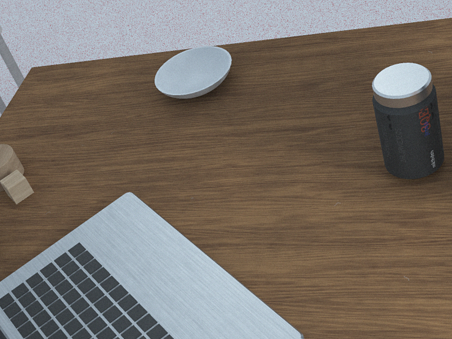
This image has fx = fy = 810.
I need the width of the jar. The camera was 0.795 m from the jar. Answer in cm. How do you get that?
Distance = 79.5 cm, as given
Edge pixels: (377, 125), (439, 117)
Size in pixels = √((439 - 377)² + (125 - 117)²) = 63 px
True size = distance × size in pixels / focal length = 79.5 × 63 / 810 = 6.2 cm
